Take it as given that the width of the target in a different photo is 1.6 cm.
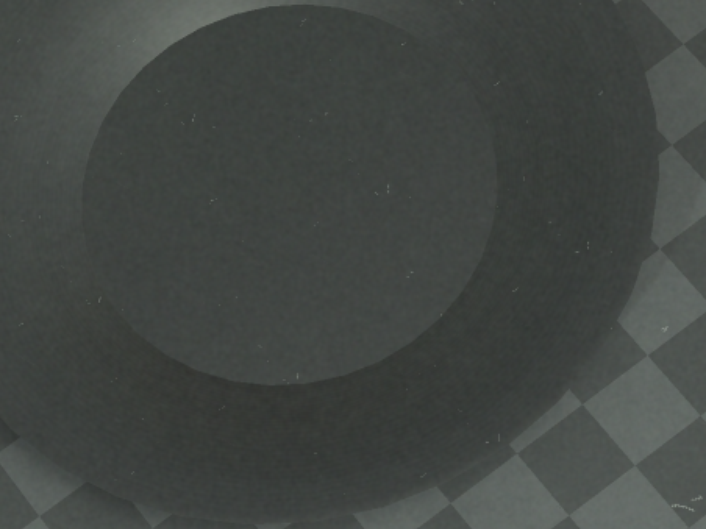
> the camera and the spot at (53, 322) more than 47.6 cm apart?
yes
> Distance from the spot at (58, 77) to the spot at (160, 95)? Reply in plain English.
Straight line: 2.6 cm.
